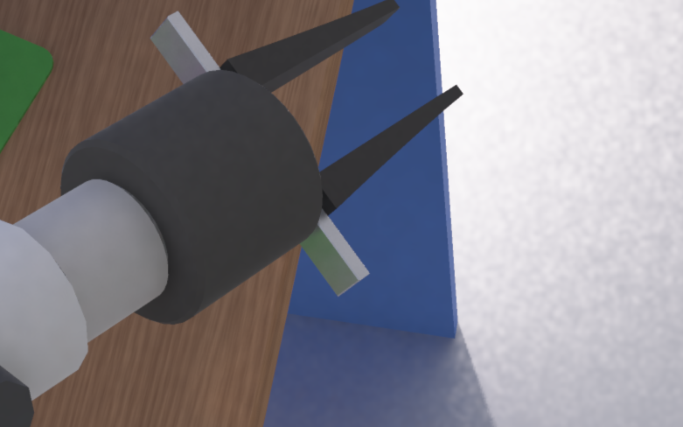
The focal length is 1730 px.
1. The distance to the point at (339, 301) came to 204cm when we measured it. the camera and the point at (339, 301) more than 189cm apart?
yes
